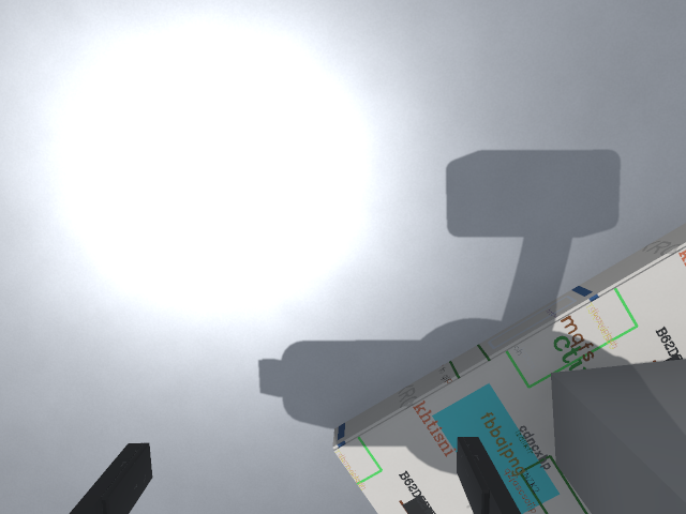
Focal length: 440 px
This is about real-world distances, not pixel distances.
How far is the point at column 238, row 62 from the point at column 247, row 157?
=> It's about 1.3 inches.
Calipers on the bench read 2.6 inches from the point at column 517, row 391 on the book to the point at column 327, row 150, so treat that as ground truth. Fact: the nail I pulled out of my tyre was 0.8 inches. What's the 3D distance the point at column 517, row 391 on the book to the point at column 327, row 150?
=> That's given as 2.6 inches.
